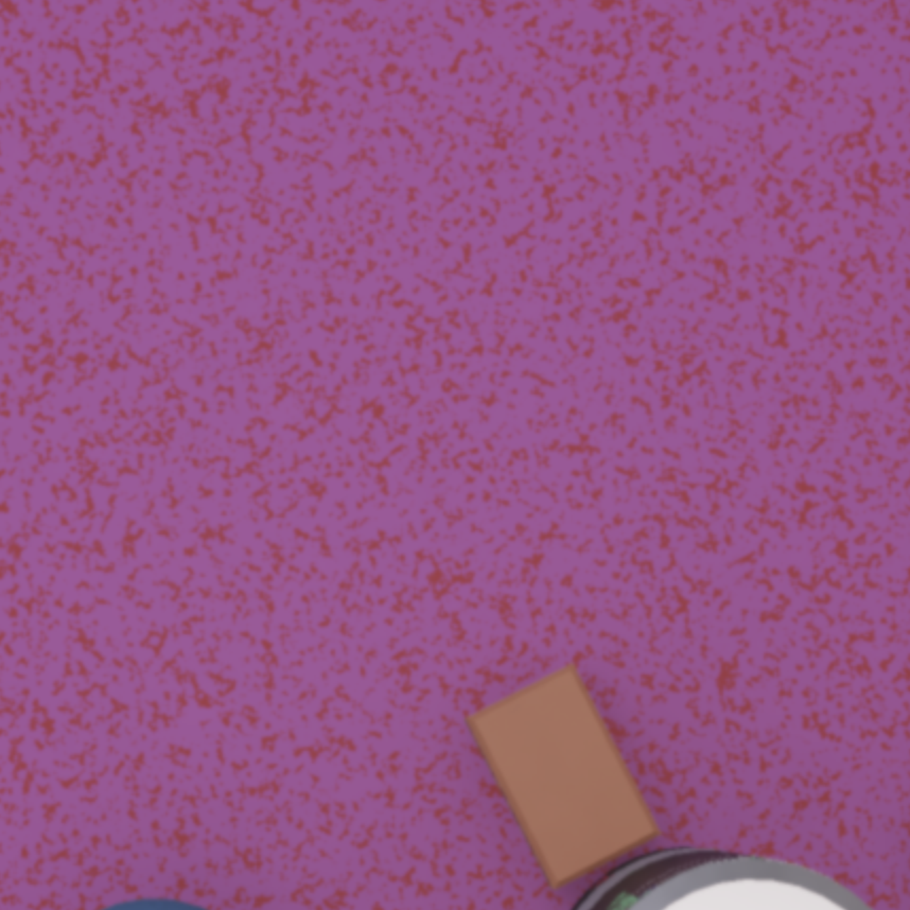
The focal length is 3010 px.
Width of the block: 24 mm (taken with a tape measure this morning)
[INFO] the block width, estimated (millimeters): 24
